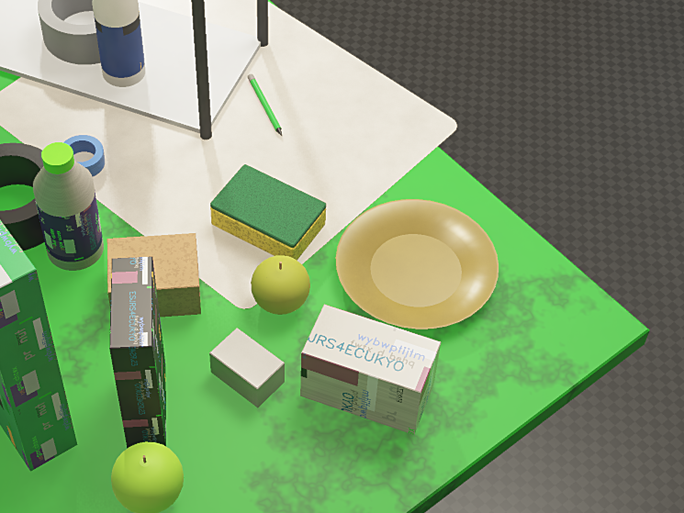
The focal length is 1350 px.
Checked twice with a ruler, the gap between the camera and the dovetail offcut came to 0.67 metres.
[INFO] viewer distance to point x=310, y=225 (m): 1.41
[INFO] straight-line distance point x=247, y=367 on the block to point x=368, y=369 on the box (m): 0.12
